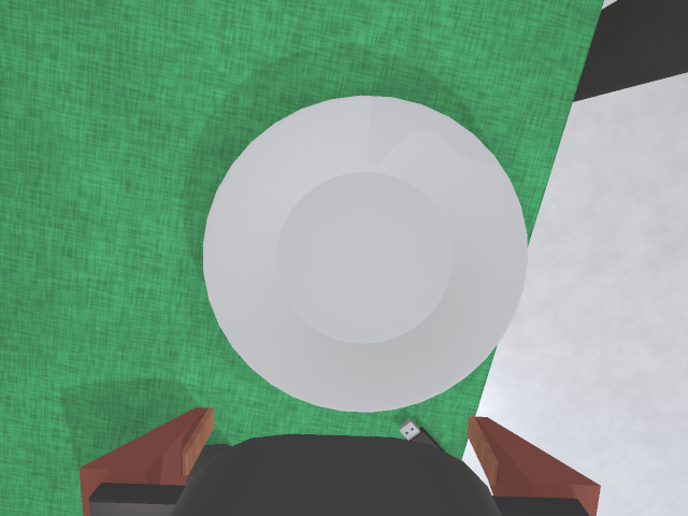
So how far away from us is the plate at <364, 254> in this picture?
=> 29.8 centimeters
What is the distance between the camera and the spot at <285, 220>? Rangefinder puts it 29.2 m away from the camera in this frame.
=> It looks closer to 29.2 centimeters, so I'd double-check that 29.2 m.
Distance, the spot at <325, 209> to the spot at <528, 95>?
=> 15.3 centimeters
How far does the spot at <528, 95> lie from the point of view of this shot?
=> 27.9 centimeters
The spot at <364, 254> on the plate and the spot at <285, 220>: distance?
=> 6 centimeters
